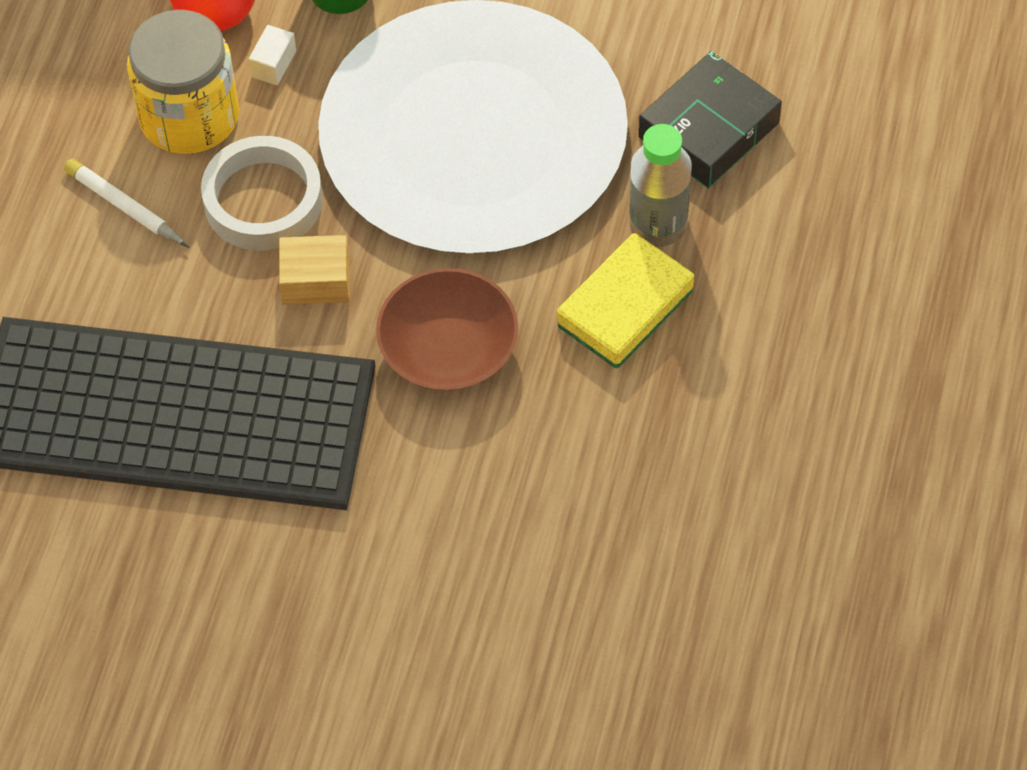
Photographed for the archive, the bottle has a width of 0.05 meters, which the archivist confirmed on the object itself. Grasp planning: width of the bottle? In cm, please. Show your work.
Real span ≈ 5.0 cm (as stated)
There's nothing to calculate: the width is 5.0 cm.
